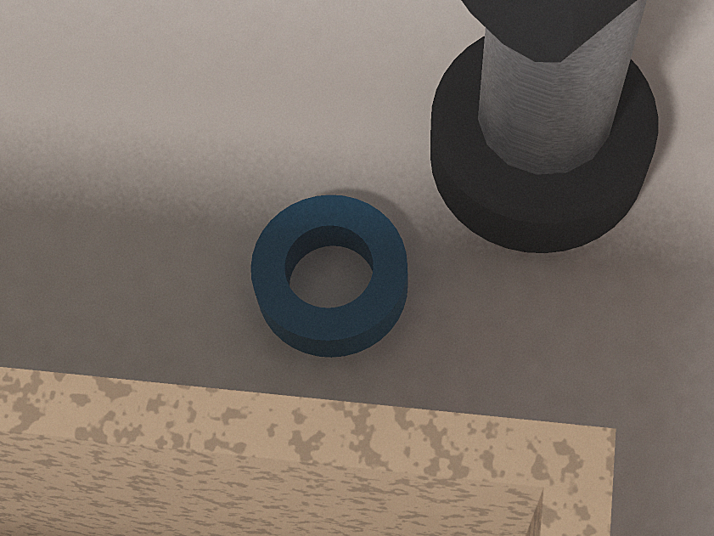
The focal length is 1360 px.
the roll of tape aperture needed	5.6 cm
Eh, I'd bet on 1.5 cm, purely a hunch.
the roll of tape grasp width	5.6 cm
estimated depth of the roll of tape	50 cm
